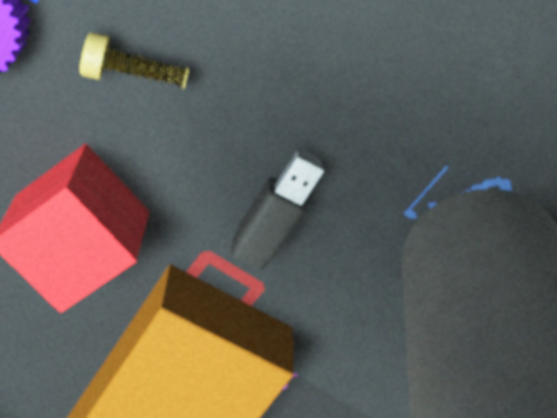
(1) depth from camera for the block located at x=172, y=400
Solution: approx. 26.7 centimetres
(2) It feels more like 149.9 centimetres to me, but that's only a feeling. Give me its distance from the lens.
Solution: approx. 26.7 centimetres
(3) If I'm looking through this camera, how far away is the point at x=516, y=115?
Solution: approx. 25 centimetres
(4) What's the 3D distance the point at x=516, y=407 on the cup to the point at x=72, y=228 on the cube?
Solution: approx. 11.9 centimetres
